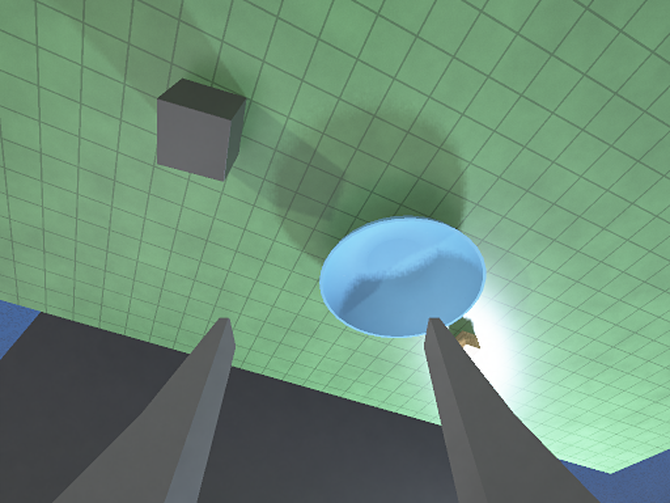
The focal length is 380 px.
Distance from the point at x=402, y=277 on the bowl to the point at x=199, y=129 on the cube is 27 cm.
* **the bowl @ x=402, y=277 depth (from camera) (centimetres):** 45
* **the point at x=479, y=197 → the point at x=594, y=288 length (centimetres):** 20
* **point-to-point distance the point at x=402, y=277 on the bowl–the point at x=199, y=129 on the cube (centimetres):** 27
